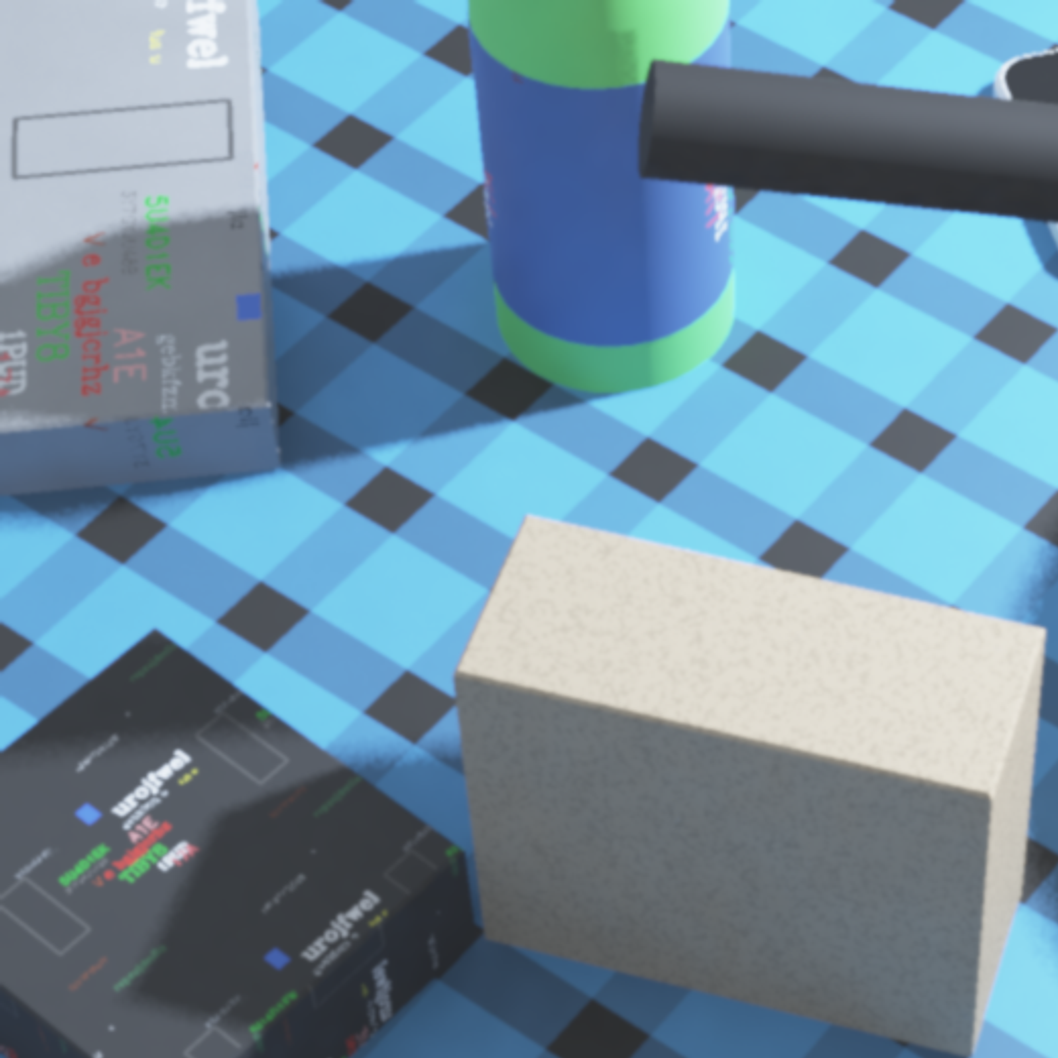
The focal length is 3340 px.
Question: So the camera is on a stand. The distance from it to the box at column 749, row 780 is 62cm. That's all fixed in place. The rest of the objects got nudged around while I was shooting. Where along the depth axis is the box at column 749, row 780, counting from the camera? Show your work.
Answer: Depth ≈ 62.0 cm (given)
So the depth is 62.0 cm.
